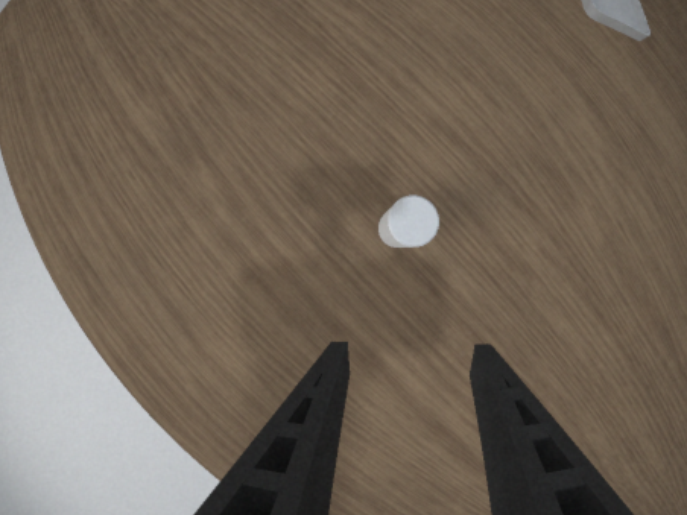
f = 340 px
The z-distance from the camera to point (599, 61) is 25 cm.
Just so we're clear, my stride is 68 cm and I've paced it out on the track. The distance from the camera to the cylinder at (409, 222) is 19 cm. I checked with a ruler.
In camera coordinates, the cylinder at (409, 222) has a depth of 19 cm.
